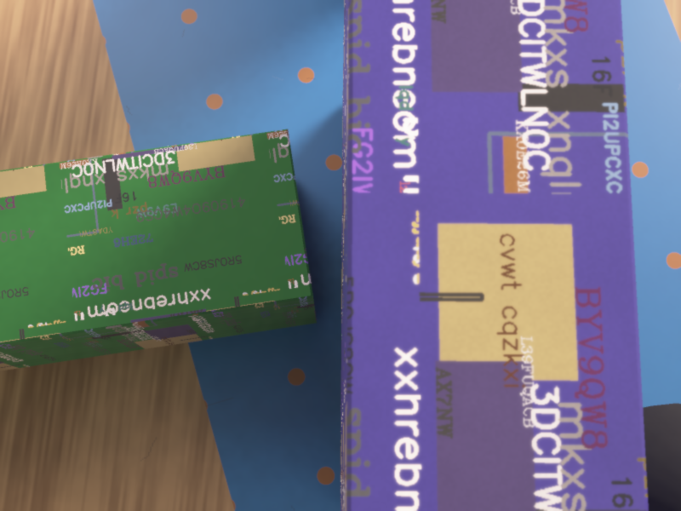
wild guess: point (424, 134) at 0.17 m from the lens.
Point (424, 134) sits 0.19 m from the camera.
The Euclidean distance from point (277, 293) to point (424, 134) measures 0.22 m.
